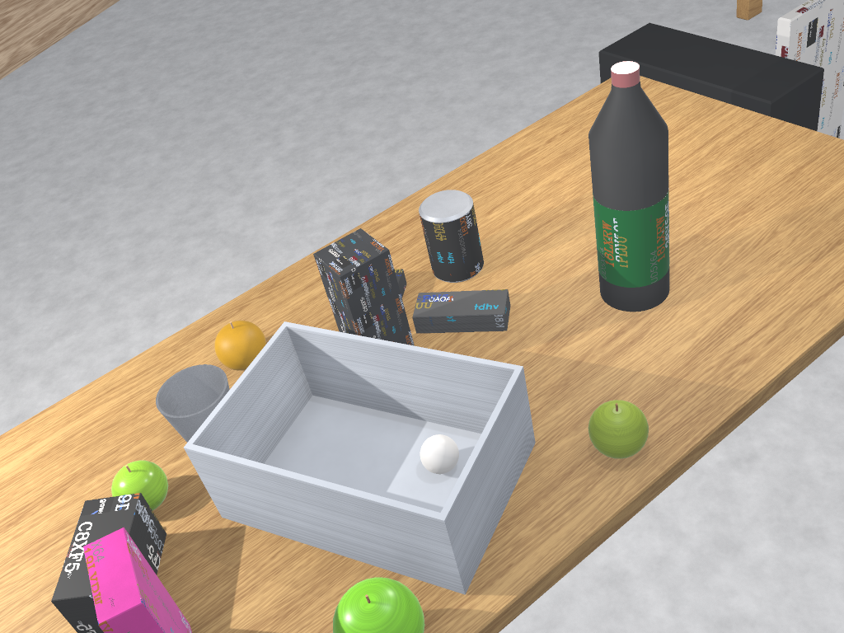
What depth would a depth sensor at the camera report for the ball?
942 mm
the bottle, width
84 mm
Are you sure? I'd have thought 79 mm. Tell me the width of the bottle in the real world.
84 mm
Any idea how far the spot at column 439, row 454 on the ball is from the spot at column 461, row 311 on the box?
244 mm
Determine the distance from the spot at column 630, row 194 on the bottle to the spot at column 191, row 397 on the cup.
580 mm
